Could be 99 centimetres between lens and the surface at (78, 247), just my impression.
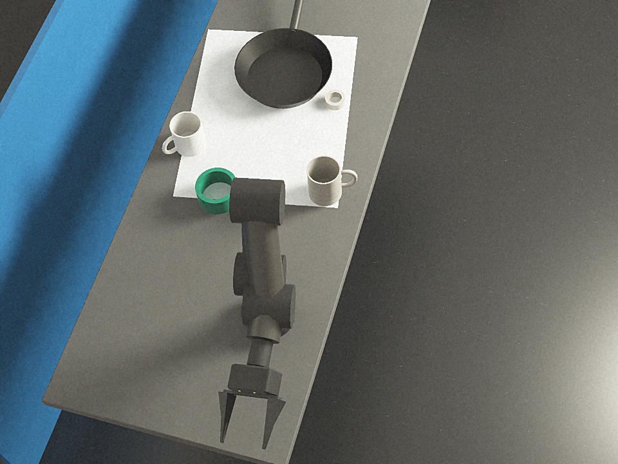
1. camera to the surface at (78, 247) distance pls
Roughly 285 centimetres
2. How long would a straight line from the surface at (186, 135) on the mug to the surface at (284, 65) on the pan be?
Roughly 31 centimetres
